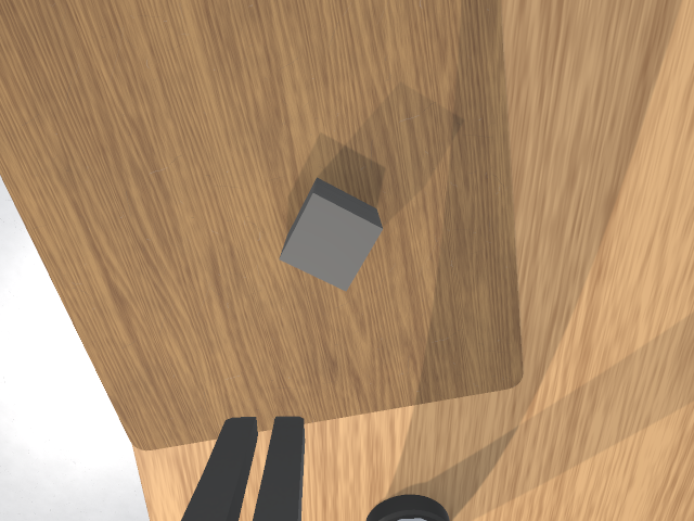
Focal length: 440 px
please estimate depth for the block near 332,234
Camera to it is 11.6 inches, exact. 11.6 inches
